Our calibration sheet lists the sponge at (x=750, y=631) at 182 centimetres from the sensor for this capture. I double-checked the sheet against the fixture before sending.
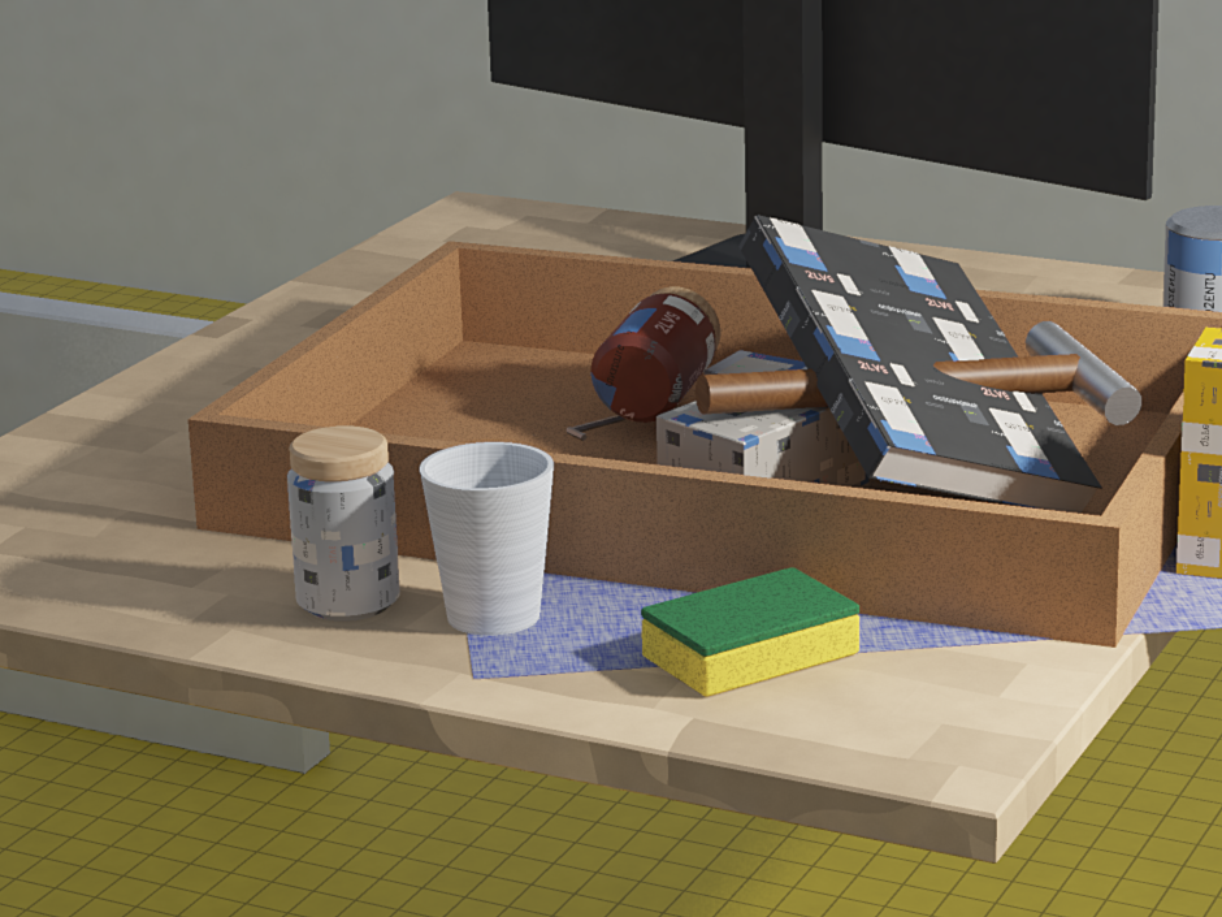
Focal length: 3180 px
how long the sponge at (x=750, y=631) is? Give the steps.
Distance from the camera = 182.0 cm (from the question)
Edges: (648, 659), (855, 603)
Span in the image = √((855 - 648)² + (659 - 603)²) = 214 px
Actual span = distance from the camera × span in the image / focal length = 182.0 × 214 / 3180 = 12.2 cm
